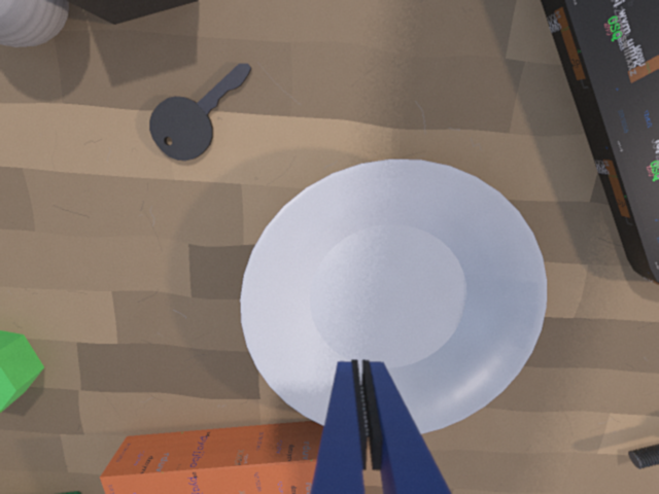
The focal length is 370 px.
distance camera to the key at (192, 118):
17.1 cm
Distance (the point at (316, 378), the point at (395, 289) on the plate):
6.4 cm
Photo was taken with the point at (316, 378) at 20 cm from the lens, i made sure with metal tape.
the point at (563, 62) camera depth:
16.5 cm
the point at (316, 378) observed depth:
20 cm
